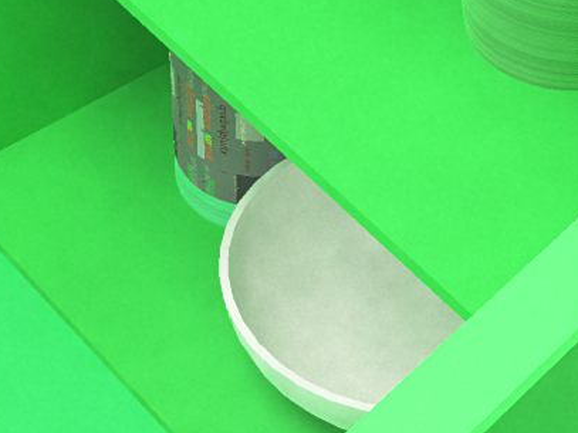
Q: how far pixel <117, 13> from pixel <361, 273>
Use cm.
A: 14.7 centimeters.
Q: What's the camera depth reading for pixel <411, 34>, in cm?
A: 65 centimeters.
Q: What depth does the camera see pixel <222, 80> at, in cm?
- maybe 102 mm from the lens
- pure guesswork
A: 63.7 centimeters.
